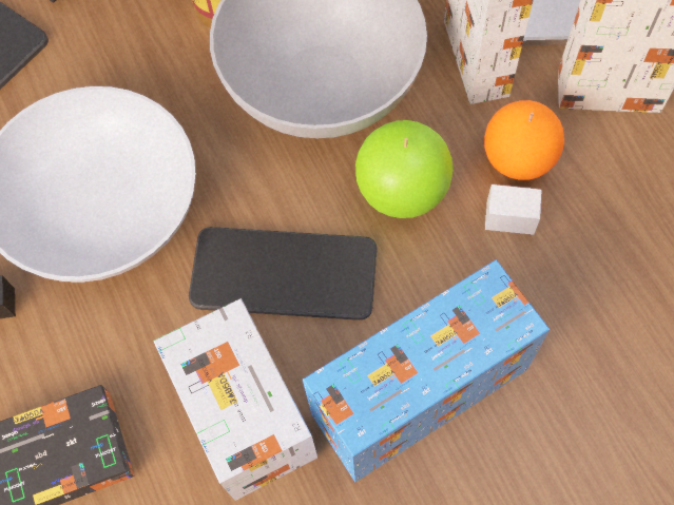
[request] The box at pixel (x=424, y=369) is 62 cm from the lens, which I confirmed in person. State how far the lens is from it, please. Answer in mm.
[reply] 620
